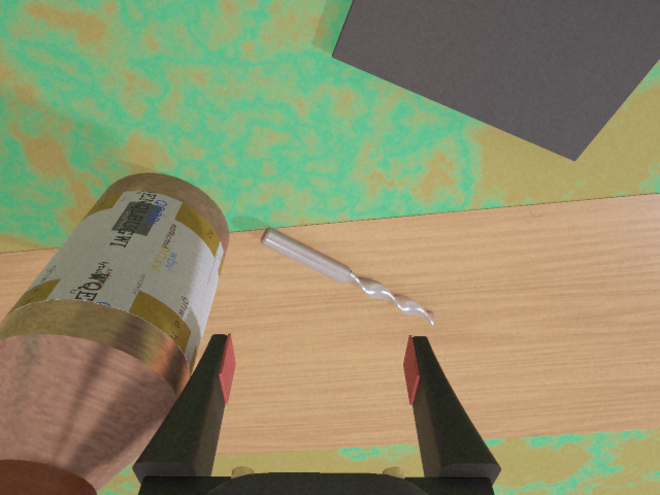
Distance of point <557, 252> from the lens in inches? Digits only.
8.1
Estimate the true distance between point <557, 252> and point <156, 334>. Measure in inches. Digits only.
7.1
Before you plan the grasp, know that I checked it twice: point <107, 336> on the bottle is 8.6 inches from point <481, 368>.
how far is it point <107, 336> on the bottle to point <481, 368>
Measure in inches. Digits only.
8.6
